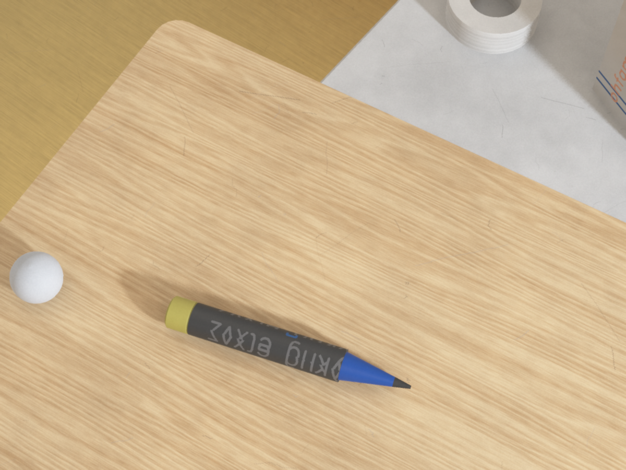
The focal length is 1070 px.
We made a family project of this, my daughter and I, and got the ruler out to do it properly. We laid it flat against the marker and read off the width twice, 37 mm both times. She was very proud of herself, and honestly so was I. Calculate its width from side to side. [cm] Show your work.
Actual size ~ 3.7 cm, as given
No estimate is needed, so the answer is 3.7 cm.
